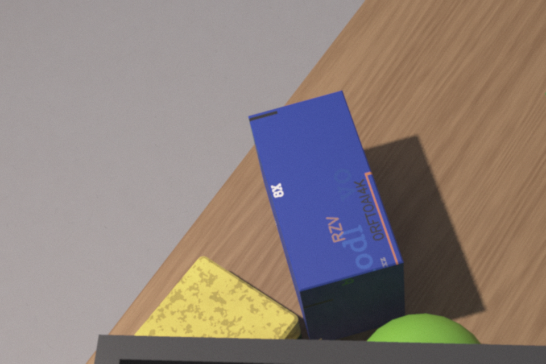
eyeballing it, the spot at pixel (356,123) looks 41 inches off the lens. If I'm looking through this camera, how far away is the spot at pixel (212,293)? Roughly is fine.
About 26 inches.

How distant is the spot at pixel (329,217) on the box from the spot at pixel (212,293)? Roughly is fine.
About 4 inches.

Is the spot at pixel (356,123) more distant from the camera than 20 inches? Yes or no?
Yes.

